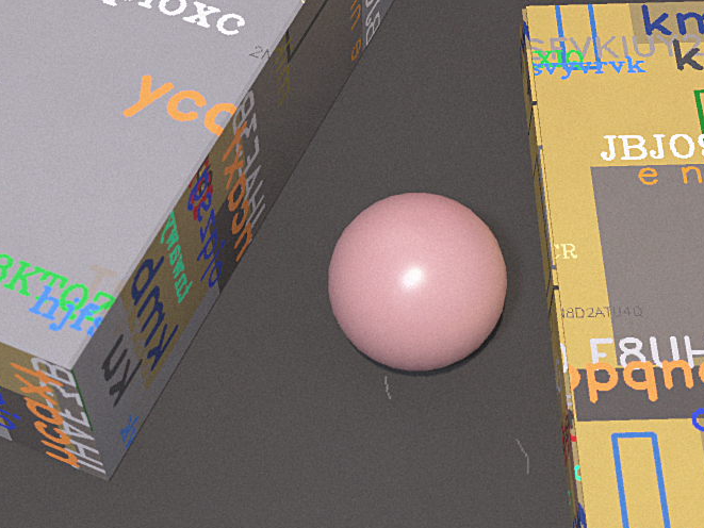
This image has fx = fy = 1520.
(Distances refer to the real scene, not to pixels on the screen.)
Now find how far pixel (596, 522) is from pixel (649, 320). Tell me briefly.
Roughly 5.1 cm in a straight line.

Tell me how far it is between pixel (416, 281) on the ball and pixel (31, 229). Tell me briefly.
It's about 8 cm.

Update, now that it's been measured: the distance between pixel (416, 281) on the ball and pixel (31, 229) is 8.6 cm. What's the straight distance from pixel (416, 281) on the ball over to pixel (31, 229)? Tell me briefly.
It comes to 8.6 cm.

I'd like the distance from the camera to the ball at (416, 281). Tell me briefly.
That's 34.1 cm.

